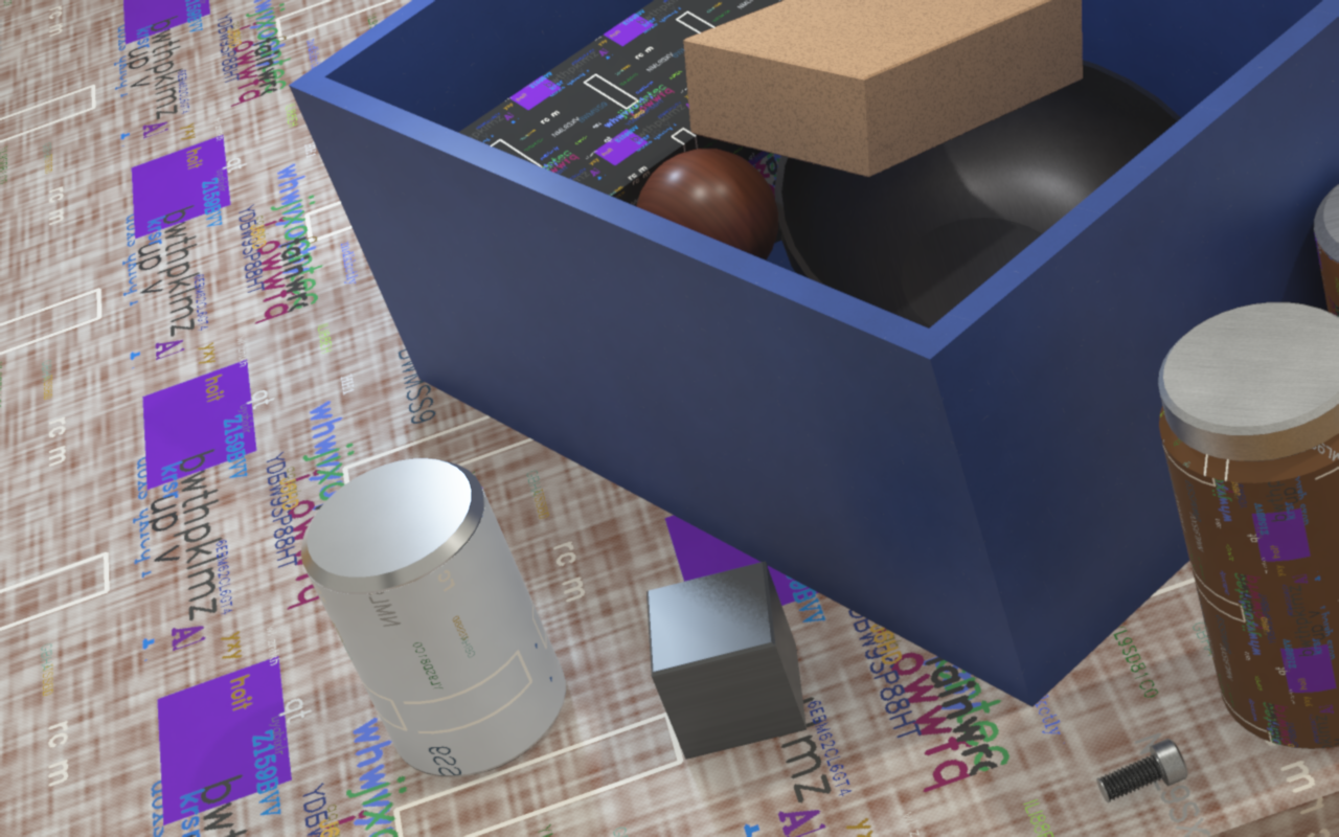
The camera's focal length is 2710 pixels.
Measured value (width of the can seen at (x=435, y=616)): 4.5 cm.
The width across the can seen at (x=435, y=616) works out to 4.5 cm.
